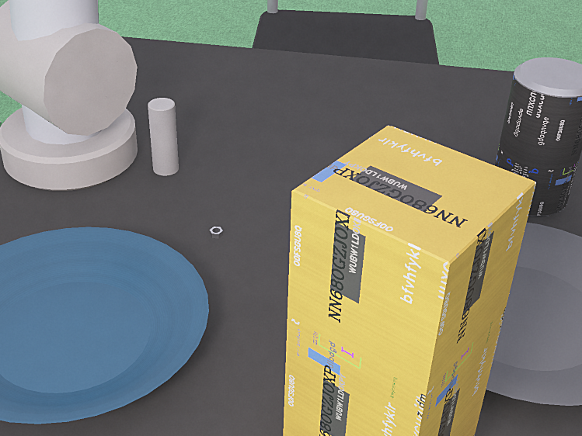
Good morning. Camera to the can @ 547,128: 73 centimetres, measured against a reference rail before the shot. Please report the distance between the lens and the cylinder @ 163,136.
80.2 centimetres
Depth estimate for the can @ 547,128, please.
73 centimetres
